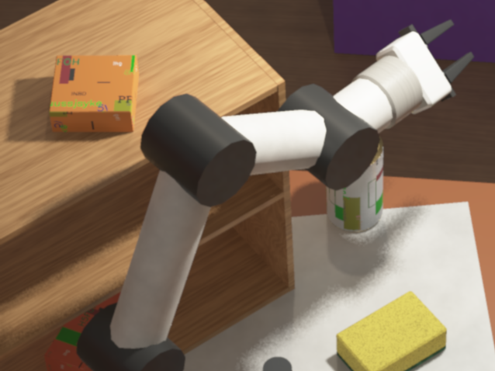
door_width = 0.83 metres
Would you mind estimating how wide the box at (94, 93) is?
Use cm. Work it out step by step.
Depth ~ 207.6 cm
Opposite edges: (51, 93), (136, 93)
Size in the image = 136 - 51 = 85 px
Focal length ~ 2090 px
Actual size = depth * size in the image / focal length = 207.6 * 85 / 2090 = 8.4 cm
